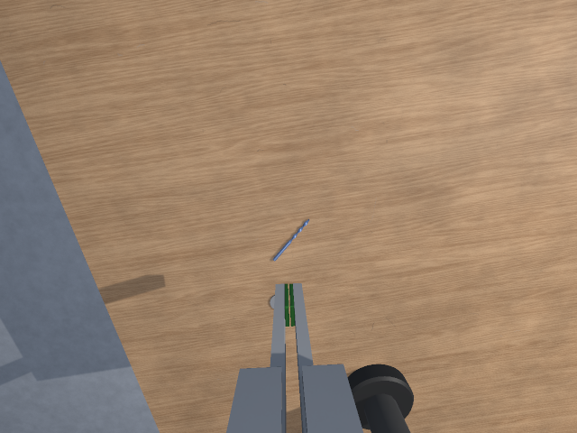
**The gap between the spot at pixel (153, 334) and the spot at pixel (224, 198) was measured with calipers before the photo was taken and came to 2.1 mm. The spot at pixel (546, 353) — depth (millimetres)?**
Approximately 299 mm

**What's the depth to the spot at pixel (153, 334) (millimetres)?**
Approximately 270 mm

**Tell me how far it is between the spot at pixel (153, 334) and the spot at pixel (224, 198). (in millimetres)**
That 2.1 mm doesn't fit this picture. I'd estimate 189 mm.

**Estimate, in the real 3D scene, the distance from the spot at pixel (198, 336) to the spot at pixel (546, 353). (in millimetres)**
Approximately 452 mm

